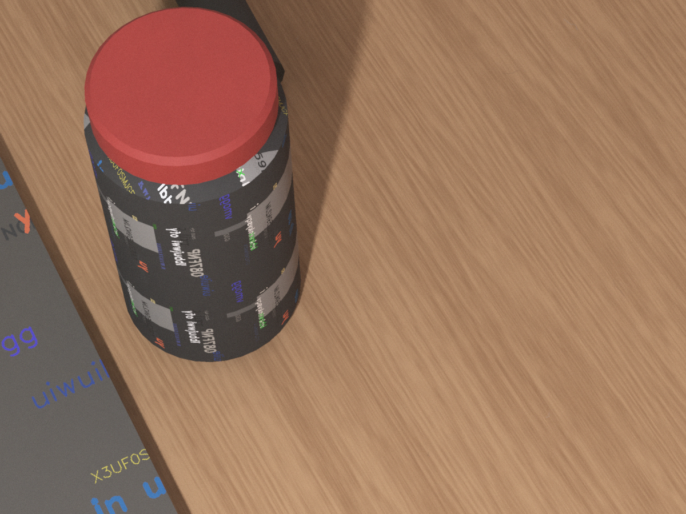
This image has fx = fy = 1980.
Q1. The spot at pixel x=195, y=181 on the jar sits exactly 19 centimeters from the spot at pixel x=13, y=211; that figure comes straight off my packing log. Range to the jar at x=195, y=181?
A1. ~78.7 centimeters.

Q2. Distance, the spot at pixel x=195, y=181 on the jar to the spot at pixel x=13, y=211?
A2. 19 centimeters.

